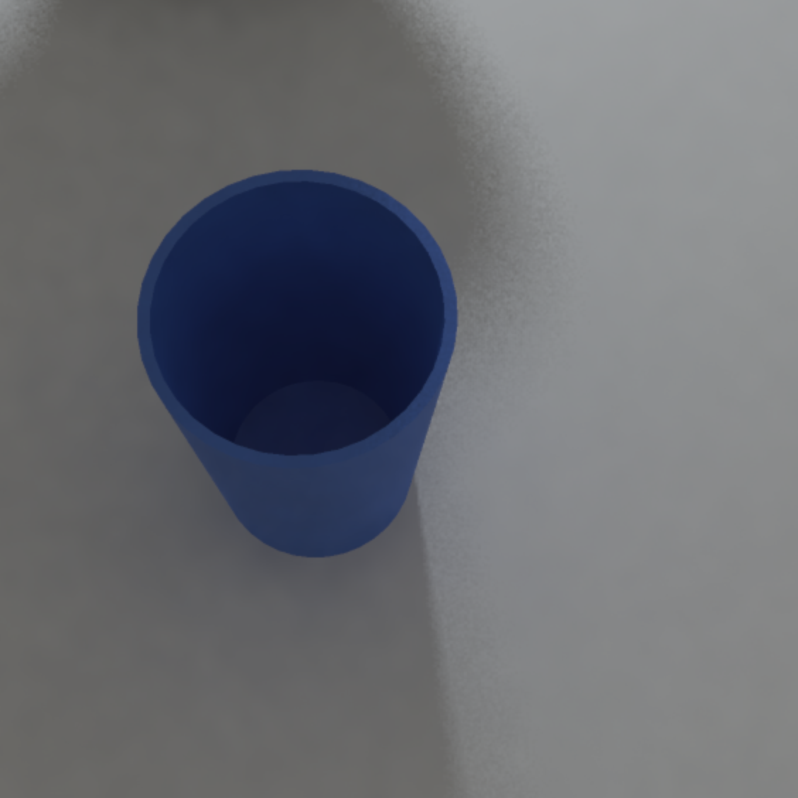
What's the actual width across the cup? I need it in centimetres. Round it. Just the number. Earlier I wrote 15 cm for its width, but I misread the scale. 7
